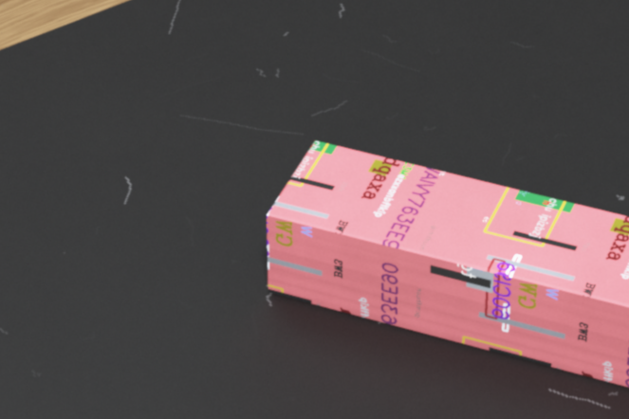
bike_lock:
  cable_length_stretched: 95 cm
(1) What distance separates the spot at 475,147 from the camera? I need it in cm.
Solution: 92.8 cm.
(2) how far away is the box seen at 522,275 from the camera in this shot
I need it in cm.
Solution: 81.6 cm.
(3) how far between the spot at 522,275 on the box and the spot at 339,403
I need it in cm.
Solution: 7.5 cm.
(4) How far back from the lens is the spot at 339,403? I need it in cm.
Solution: 82.2 cm.
